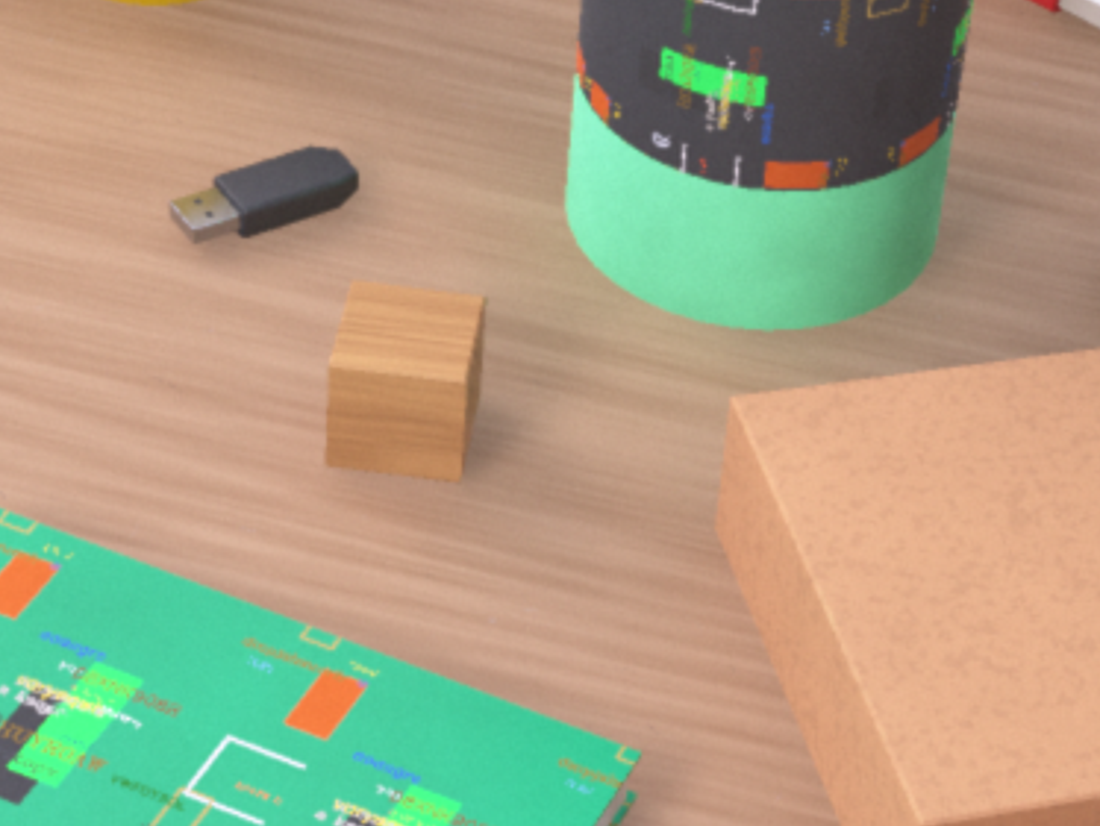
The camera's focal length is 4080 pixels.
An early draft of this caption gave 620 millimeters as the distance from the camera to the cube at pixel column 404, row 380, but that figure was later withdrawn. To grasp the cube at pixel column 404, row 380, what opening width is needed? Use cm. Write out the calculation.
Distance ≈ 85.7 cm
Opposite edges: (329, 371), (478, 390)
Apparent span = √((478 - 329)² + (390 - 371)²) = 150 px
True span = distance × apparent span / focal length = 85.7 × 150 / 4080 = 3.2 cm
